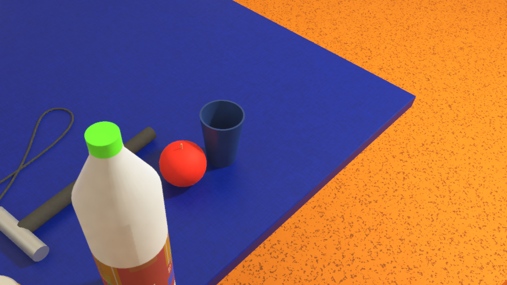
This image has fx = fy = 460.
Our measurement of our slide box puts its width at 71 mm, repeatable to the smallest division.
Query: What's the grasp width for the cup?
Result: 62 mm
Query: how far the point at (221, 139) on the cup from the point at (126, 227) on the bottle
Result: 322 mm
